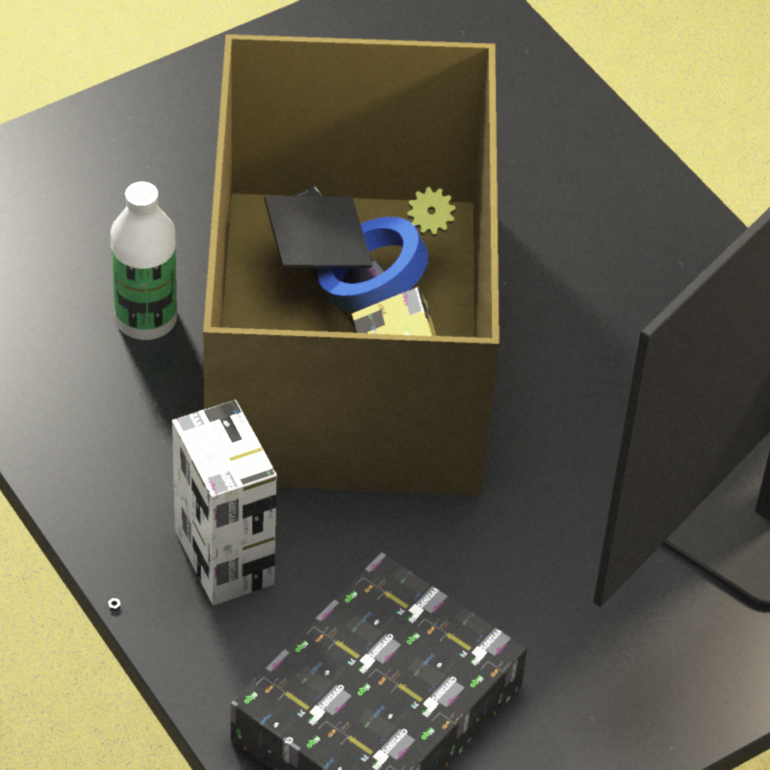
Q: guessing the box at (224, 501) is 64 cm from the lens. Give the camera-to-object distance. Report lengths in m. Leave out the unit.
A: 2.42
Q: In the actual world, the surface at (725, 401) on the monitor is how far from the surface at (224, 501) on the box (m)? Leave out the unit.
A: 0.44
